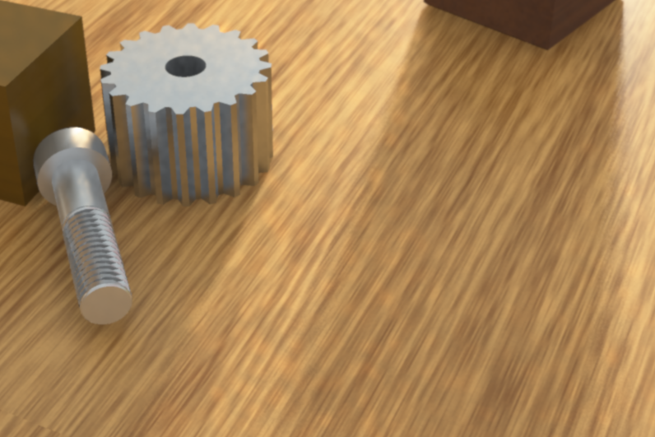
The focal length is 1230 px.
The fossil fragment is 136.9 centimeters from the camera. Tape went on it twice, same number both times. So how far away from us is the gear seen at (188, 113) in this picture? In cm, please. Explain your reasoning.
Actual size ~ 3.5 cm
Opposite edges: (105, 121), (272, 109)
Size in the image = sqrt((272 - 105)**2 + (121 - 109)**2) = 167 px
Distance from the camera = focal length * actual size / size in the image = 1230 * 3.5 / 167 = 25.8 cm
